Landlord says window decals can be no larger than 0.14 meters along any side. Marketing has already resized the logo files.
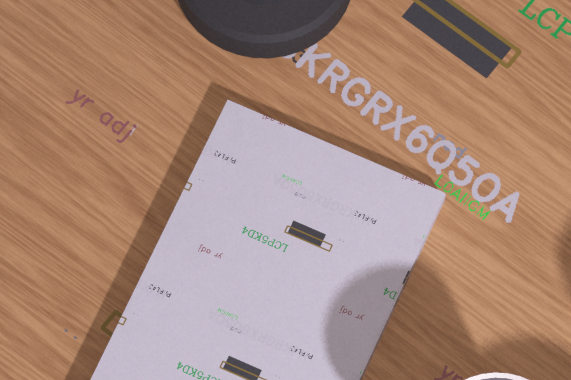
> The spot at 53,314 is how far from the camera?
2.12 meters.
